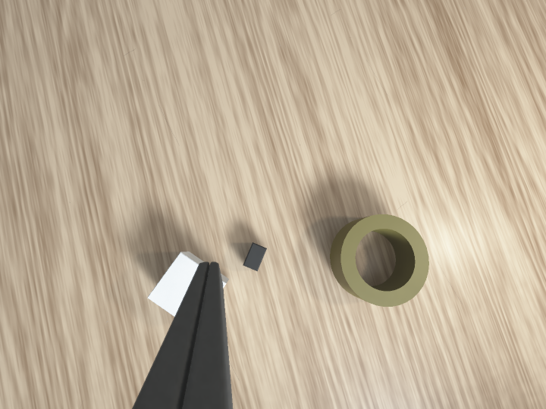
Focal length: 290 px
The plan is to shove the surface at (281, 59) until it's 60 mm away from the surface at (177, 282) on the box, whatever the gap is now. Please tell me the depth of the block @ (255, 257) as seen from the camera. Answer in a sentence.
Relative to the camera, the block @ (255, 257) sits at a depth of 364 mm.

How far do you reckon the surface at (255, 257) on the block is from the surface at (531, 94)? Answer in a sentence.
The direct distance between the surface at (255, 257) on the block and the surface at (531, 94) works out to 511 mm.

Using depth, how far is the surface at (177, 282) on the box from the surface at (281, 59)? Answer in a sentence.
Between the surface at (177, 282) on the box and the surface at (281, 59), the distance is 349 mm.

